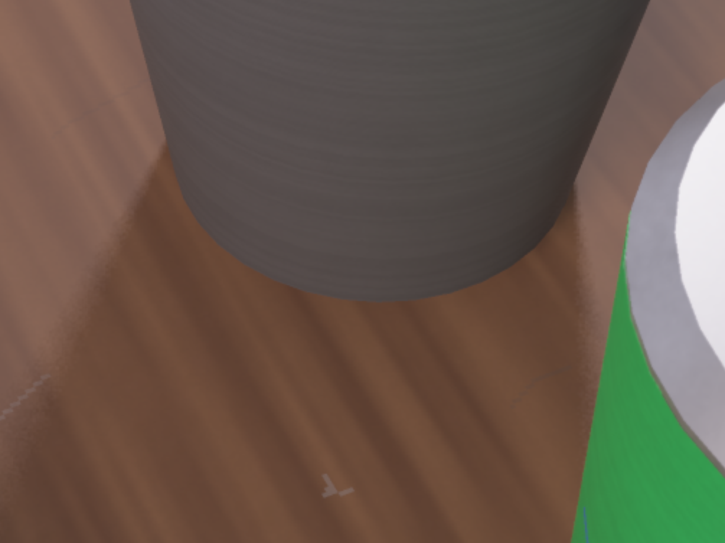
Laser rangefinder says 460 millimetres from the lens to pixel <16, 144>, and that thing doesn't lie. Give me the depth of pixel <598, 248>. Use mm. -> 449 millimetres
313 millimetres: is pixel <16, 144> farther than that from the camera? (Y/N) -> Y
